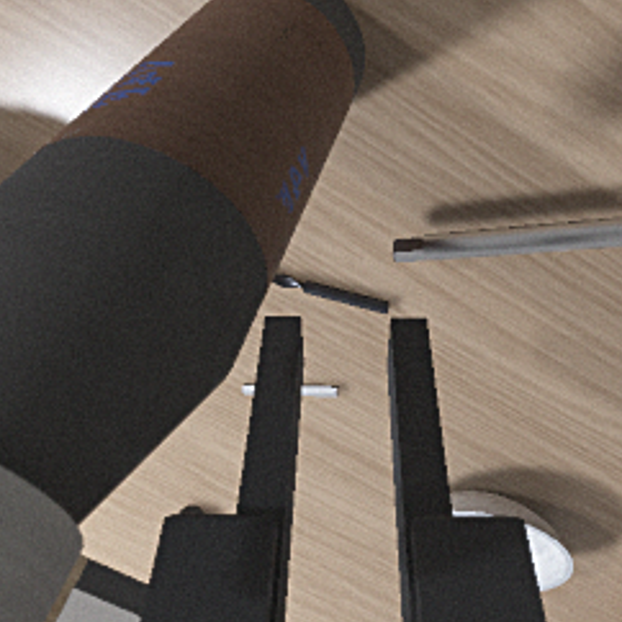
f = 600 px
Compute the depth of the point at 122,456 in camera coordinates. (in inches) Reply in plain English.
Depth: 3.1 inches.

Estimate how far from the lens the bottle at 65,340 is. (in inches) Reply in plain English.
About 2.8 inches.

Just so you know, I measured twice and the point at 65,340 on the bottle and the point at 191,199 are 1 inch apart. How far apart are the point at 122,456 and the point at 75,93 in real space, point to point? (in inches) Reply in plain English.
I get 5.8 inches.

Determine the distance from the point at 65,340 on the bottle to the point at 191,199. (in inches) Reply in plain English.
Straight line: 1 inch.

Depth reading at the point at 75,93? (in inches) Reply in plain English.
That's 7.3 inches.

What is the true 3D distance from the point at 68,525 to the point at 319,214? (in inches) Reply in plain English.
5.5 inches

